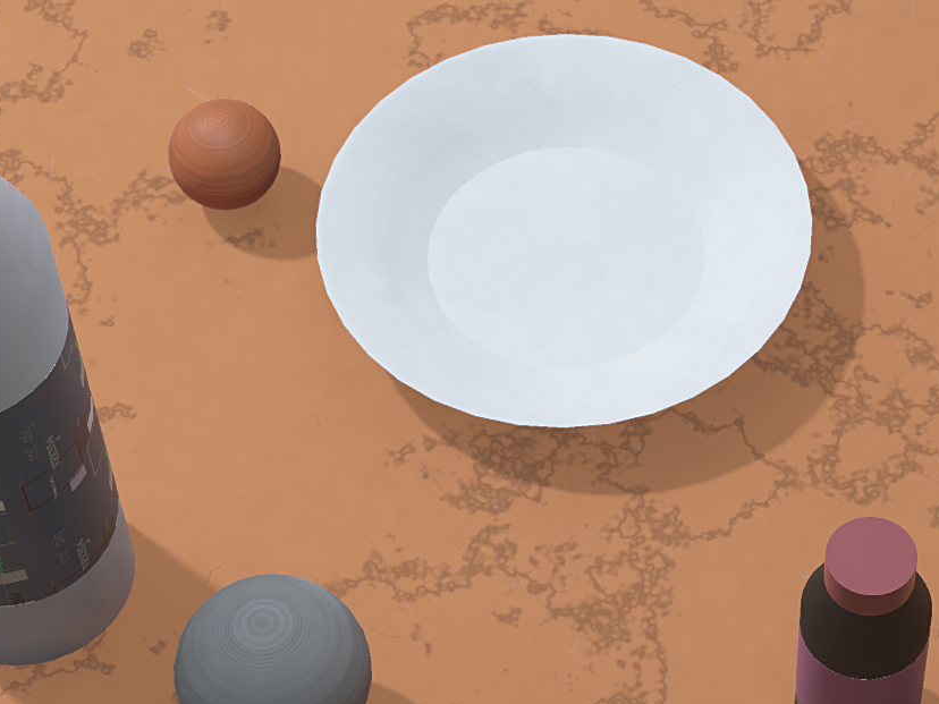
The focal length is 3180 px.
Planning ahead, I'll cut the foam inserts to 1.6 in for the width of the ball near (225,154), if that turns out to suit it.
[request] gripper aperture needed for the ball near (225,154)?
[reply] Maybe 1.7 in.
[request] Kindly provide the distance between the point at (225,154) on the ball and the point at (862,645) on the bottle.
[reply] Roughly 13.2 in in a straight line.
